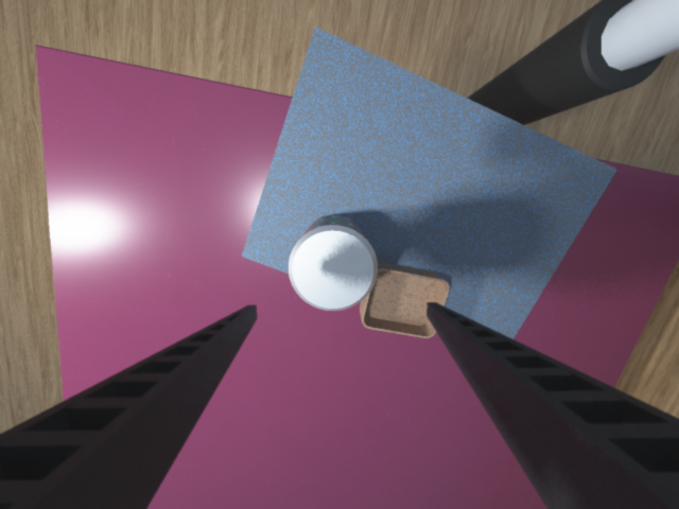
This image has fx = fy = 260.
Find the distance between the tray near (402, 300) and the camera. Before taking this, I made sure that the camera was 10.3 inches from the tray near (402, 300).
10.3 inches.
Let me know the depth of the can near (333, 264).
6.5 inches.
